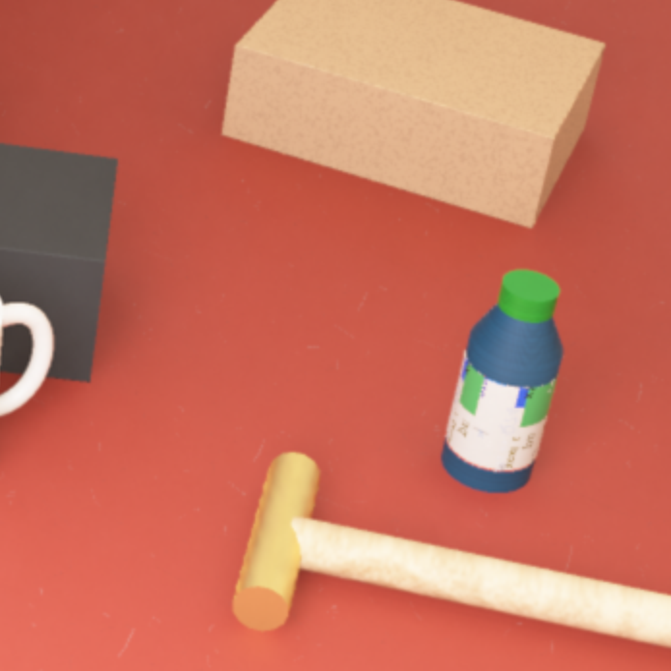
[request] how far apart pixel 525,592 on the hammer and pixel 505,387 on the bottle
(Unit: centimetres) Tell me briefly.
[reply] About 11.6 cm apart.
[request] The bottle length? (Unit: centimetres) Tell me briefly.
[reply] Approximately 12.3 cm.
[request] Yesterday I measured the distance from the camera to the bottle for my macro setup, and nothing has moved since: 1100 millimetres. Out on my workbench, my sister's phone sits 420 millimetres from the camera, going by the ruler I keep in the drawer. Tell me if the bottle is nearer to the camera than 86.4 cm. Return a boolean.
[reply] False
